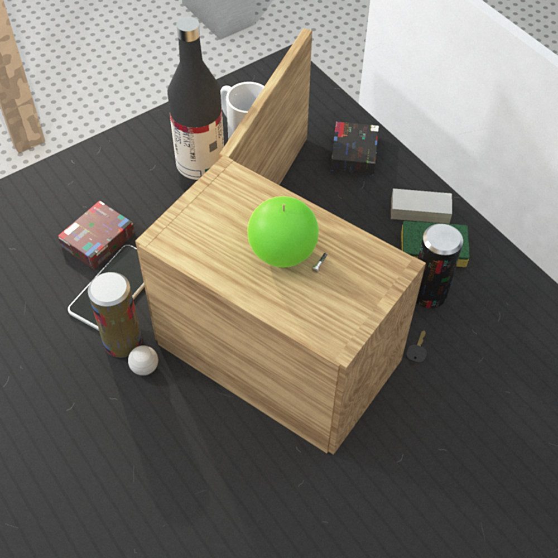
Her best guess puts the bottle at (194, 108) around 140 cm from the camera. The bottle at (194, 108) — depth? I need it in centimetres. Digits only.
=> 119.7
